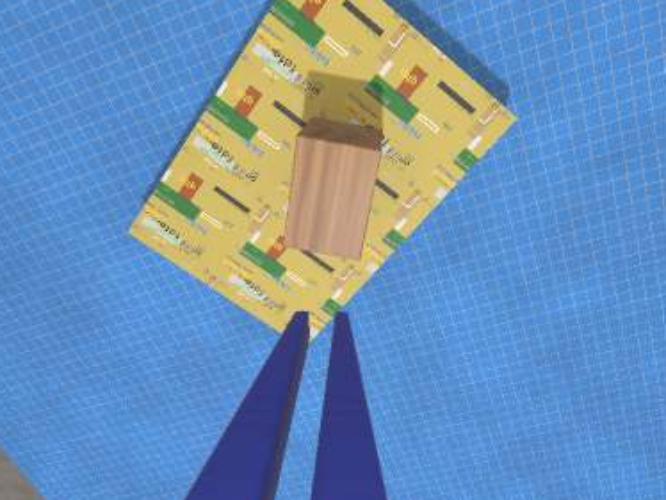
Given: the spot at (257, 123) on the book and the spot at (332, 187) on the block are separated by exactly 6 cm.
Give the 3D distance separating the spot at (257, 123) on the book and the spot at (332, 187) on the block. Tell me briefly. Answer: Straight line: 6 cm.
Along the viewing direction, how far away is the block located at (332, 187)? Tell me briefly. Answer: 17.2 cm.
